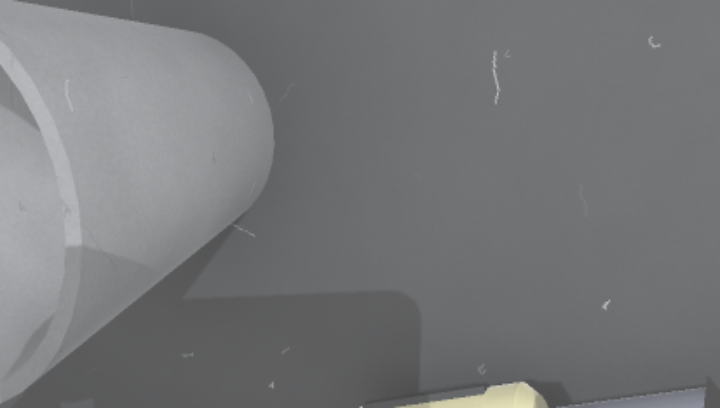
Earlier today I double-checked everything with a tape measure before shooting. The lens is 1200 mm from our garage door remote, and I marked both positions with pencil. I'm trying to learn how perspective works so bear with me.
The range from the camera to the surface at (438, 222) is 180 mm.
